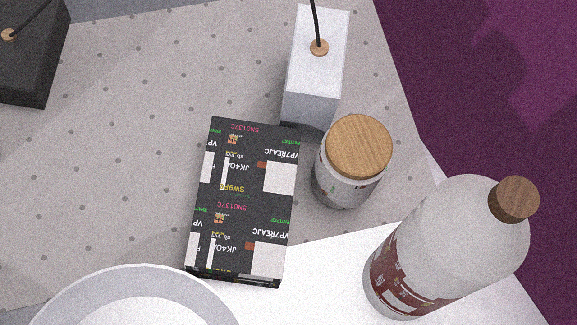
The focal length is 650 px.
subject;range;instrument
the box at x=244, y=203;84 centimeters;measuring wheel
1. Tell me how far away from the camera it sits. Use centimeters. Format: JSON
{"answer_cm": 84}
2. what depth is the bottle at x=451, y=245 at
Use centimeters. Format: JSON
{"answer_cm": 59.7}
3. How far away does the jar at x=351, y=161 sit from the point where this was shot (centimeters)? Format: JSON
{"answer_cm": 80.3}
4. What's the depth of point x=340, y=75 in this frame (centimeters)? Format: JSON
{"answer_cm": 82.4}
